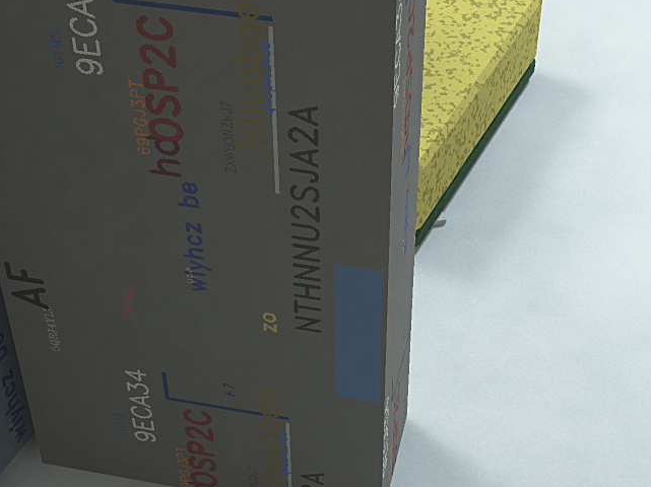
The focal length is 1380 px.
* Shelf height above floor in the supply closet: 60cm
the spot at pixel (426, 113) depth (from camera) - 42.2cm
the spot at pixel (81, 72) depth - 27.3cm
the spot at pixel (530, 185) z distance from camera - 45cm
